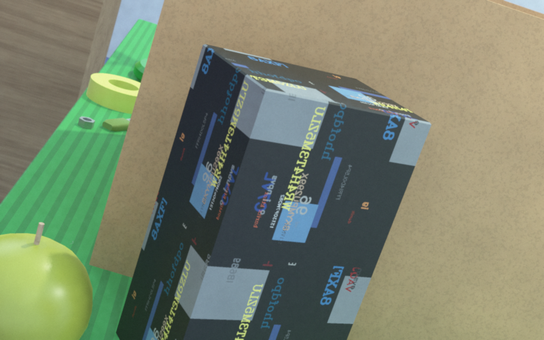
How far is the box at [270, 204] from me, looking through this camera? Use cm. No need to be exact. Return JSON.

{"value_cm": 37}

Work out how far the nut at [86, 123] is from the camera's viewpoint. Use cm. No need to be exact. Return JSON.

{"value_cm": 75}

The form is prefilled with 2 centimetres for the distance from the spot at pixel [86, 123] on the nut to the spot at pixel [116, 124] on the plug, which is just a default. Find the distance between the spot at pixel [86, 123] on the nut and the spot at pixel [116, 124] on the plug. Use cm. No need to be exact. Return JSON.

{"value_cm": 3}

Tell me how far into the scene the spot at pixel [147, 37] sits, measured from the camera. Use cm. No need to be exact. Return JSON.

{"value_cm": 125}

